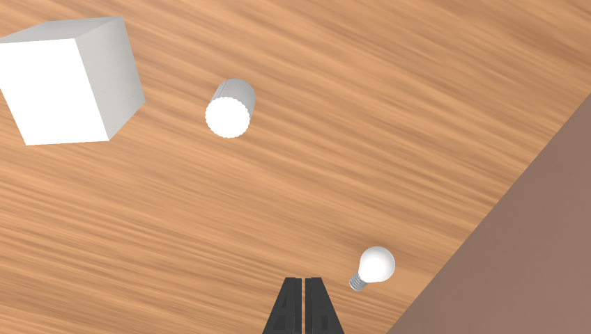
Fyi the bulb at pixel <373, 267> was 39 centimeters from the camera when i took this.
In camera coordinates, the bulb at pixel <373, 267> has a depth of 39 centimeters.
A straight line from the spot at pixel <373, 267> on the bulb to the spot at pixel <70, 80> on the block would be 29.5 centimeters long.
